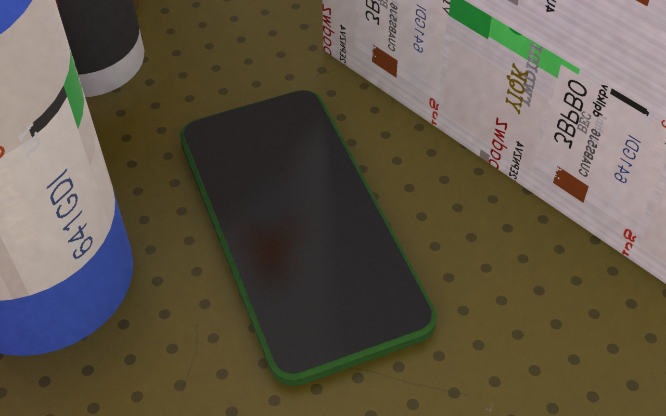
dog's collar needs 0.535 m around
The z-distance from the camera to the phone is 0.391 m.
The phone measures 0.068 m across.
